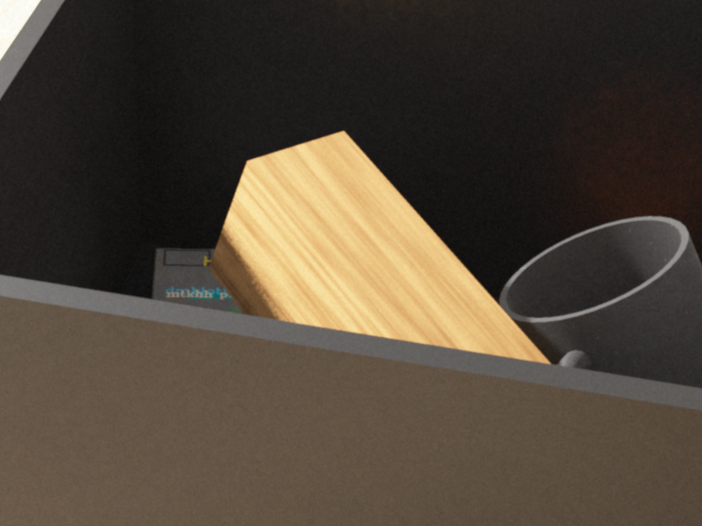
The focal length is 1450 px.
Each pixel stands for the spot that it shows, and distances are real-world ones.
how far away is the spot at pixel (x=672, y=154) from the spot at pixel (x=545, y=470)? 30.2cm
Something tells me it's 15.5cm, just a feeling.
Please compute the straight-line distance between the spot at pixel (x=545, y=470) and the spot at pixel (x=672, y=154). 30.2cm
